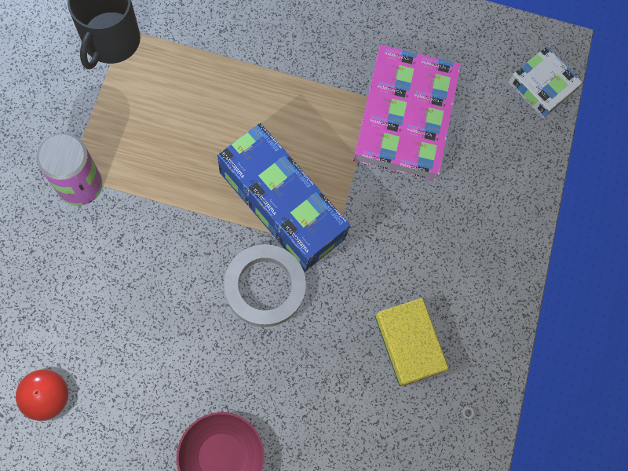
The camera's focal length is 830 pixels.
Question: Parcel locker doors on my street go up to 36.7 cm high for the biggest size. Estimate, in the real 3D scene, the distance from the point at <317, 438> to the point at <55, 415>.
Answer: 35.1 cm

